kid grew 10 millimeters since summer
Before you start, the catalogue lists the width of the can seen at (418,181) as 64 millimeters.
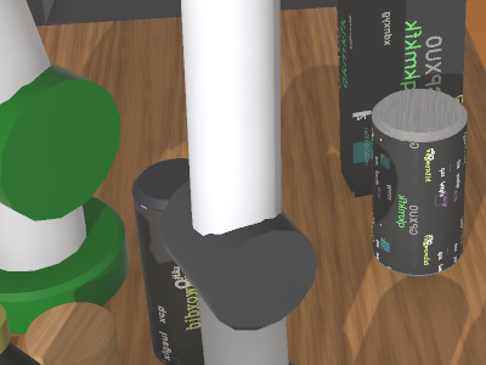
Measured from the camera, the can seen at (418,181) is 803 millimeters away.
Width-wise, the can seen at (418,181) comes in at 64 millimeters.
